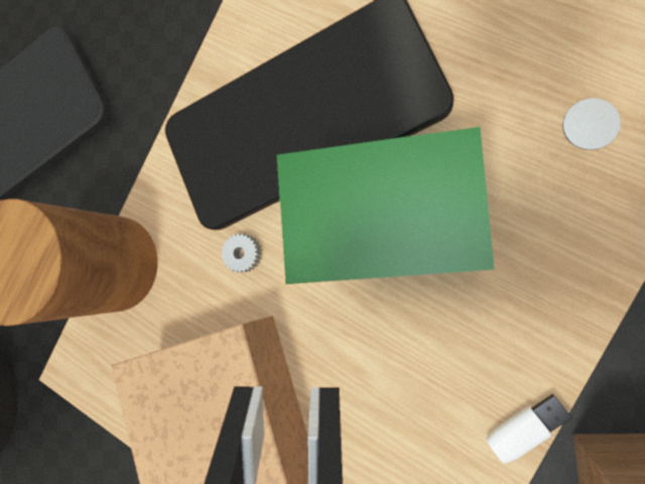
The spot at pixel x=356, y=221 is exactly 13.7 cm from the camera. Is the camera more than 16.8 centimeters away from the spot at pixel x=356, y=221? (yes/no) no
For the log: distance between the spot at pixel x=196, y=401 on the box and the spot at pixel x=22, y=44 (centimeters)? 18.9 centimeters
